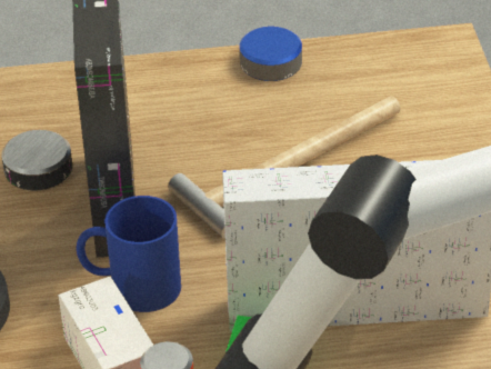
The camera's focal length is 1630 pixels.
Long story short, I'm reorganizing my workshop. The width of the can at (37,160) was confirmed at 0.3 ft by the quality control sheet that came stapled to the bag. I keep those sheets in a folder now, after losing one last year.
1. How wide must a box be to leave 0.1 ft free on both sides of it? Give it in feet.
0.5 ft.
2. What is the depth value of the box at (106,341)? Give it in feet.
6.2 ft.
